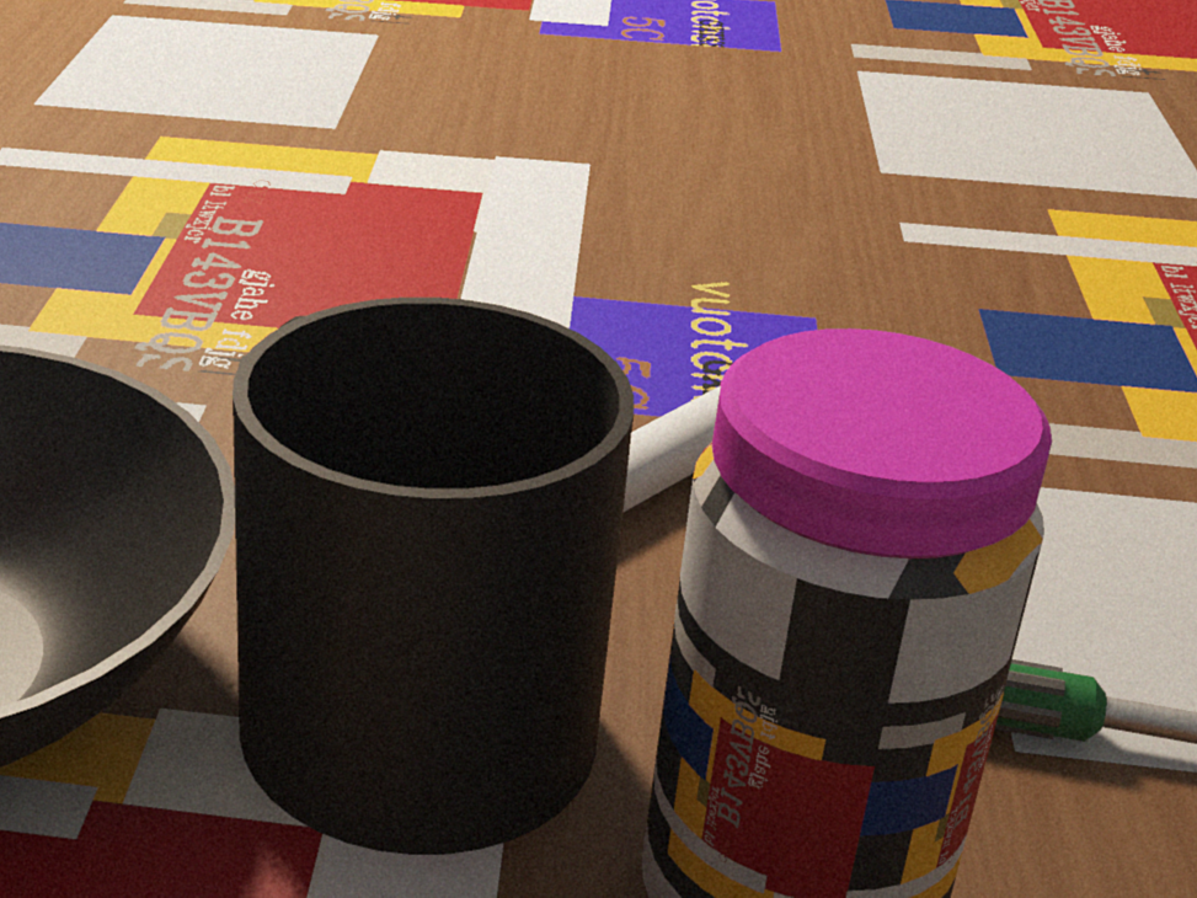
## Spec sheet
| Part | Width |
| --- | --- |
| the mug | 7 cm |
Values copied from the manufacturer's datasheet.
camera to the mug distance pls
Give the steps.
Real size ≈ 7.0 cm (from the question)
Opposite edges: (236, 575), (615, 575)
Size in the image = 615 - 236 = 379 px
Focal length ≈ 1800 px
Depth = focal length · real size / size in the image = 1800 · 7.0 / 379 = 33.2 cm
